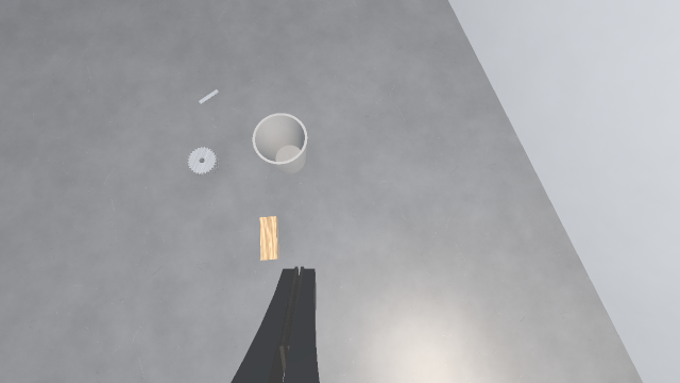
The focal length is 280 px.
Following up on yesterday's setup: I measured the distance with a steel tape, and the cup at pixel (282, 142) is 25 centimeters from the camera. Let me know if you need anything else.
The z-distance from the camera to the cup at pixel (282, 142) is 25 centimeters.
